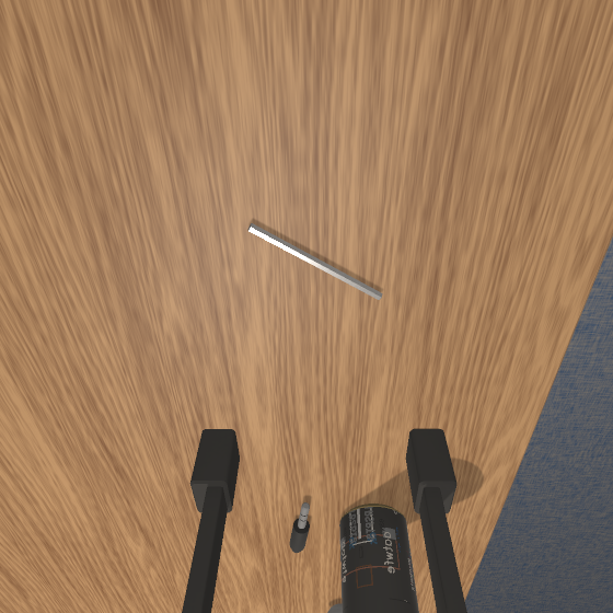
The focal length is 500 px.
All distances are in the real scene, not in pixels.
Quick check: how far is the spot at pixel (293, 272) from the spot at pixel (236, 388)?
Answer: roughly 95 millimeters
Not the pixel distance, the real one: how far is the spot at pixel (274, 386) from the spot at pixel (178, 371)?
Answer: roughly 59 millimeters
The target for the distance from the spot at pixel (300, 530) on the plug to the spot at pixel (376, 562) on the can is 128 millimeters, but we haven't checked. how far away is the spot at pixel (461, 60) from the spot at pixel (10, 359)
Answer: roughly 289 millimeters
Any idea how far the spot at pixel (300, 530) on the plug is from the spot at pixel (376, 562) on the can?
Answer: roughly 71 millimeters
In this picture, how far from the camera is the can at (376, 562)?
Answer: roughly 353 millimeters
